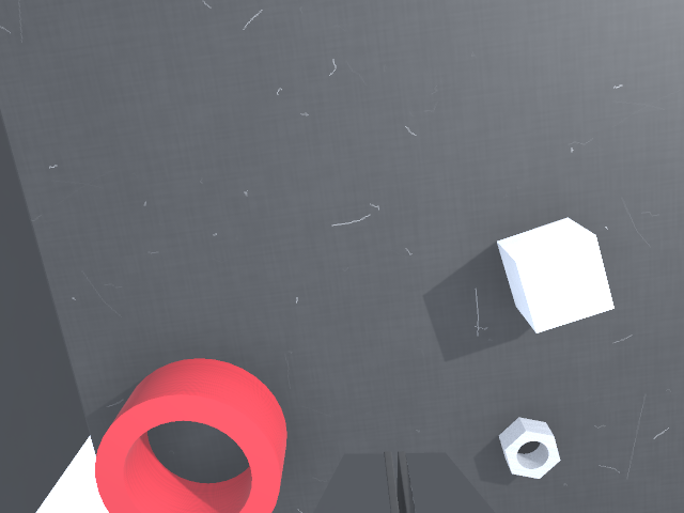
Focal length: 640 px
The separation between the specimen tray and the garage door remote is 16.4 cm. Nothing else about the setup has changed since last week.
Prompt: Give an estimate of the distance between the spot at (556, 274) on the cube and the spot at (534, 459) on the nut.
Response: 14.4 cm

